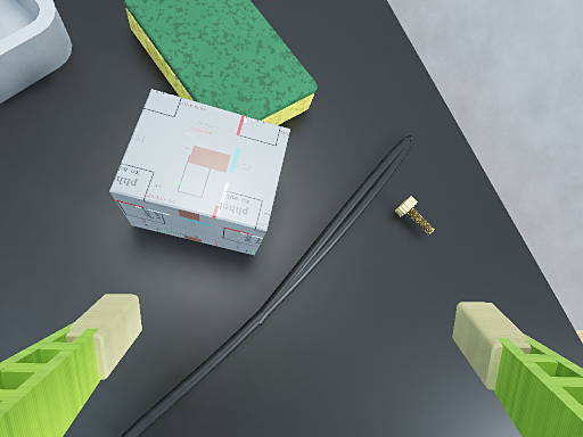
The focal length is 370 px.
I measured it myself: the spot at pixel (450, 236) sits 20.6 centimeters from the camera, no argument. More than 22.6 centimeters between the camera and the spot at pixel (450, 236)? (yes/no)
no
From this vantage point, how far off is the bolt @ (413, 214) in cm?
19.7 centimeters
